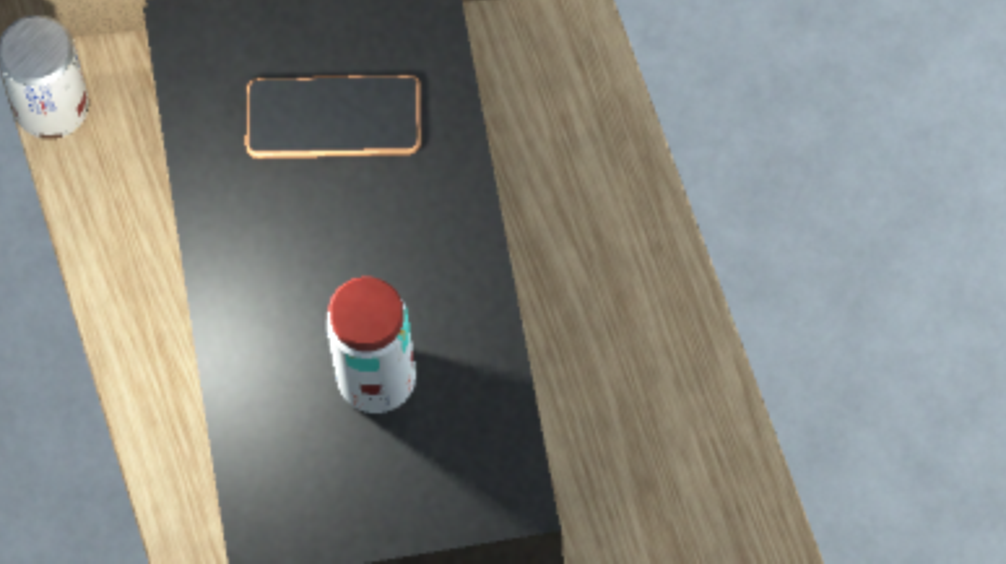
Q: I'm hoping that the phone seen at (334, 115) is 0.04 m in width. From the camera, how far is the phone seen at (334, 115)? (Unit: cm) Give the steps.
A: Real size ≈ 6.5 cm
Edge pixels: (333, 79), (334, 154)
Apparent size = √((334 - 333)² + (154 - 79)²) = 75 px
Focal length ≈ 4660 px
Distance = focal length × real size / apparent size = 4660 × 6.5 / 75 = 403.9 cm
